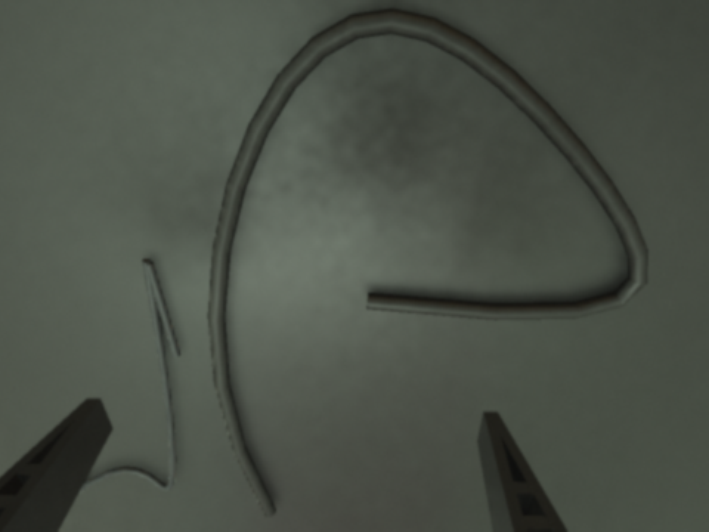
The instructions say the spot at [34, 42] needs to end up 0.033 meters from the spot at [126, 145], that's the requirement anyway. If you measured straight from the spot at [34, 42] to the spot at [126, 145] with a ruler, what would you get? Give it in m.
0.038 m
